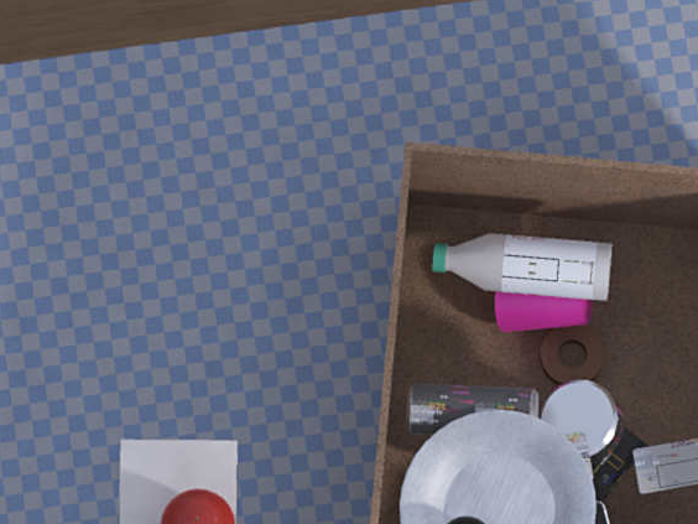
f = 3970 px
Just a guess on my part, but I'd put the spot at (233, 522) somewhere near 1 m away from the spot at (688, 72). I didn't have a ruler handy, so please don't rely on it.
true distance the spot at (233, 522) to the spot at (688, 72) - 0.8 m.
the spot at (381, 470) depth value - 4 m.
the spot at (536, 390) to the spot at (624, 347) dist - 0.1 m.
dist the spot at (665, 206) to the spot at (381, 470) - 0.5 m.
